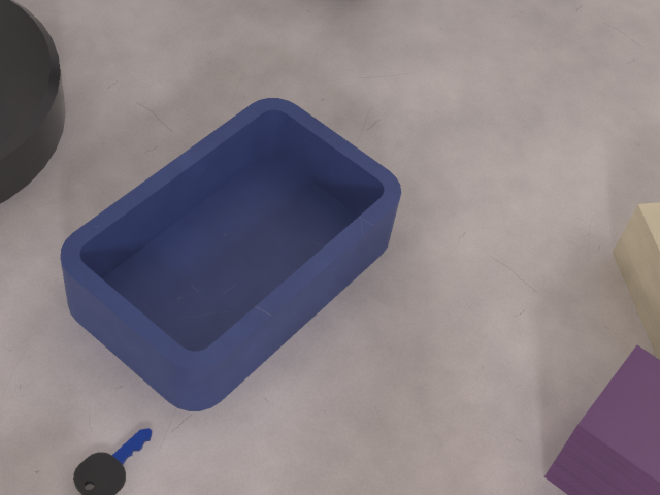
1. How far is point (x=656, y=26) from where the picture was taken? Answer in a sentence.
The depth at point (x=656, y=26) is 613 millimetres.
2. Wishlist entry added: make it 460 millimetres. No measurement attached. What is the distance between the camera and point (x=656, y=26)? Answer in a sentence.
Point (x=656, y=26) is at a depth of 613 millimetres.
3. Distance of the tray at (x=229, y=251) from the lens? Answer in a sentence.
The distance from the camera to the tray at (x=229, y=251) is 479 millimetres.
